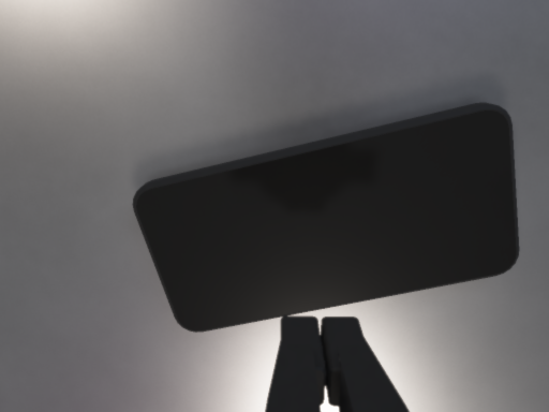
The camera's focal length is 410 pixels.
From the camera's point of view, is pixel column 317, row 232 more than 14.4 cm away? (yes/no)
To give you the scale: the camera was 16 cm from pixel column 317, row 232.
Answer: Yes.
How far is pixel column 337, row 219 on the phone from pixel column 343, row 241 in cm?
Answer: Approximately 1 cm.
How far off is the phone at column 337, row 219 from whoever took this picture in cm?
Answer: Approximately 15.8 cm.
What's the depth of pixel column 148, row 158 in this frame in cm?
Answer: Approximately 16.1 cm.
